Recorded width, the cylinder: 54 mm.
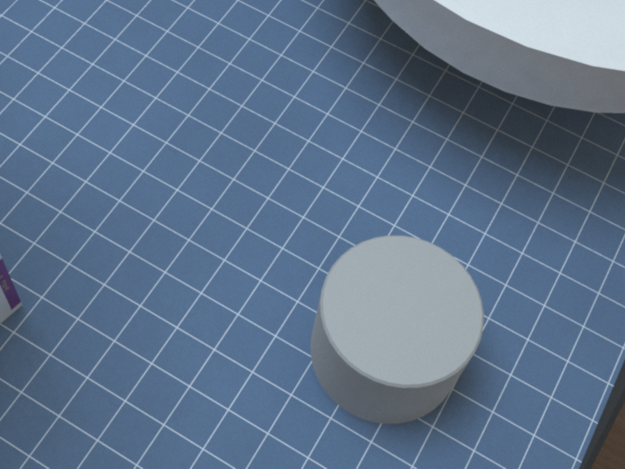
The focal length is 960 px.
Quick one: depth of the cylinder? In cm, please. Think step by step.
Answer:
Actual size ≈ 5.4 cm (given)
Endpoints: (323, 284), (461, 372)
Size in pixels = sqrt((461 - 323)^2 + (372 - 284)^2) = 164 px
Depth = focal length * actual size / size in pixels = 960 * 5.4 / 164 = 31.6 cm
